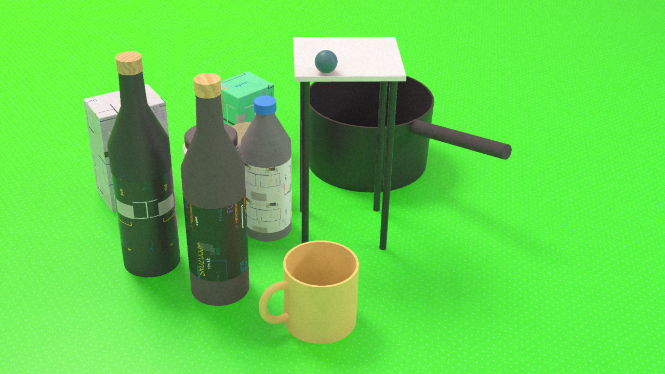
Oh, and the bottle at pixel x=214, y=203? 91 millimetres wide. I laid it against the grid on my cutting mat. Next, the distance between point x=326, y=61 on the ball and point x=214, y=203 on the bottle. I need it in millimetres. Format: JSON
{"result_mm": 265}
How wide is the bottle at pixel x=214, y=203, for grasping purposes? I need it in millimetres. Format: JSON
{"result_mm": 91}
